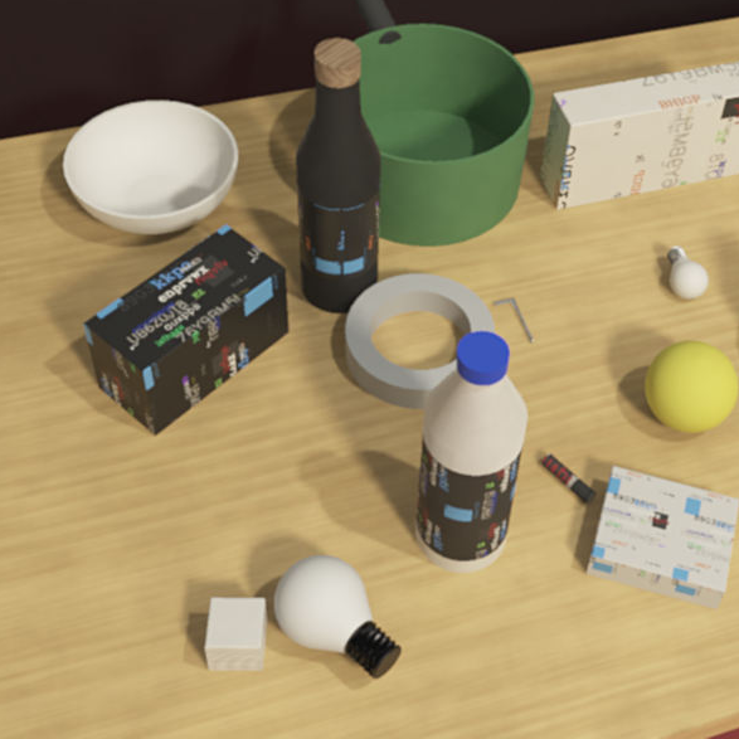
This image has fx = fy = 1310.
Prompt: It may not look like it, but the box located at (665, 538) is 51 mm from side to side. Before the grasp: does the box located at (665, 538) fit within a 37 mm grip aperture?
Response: no

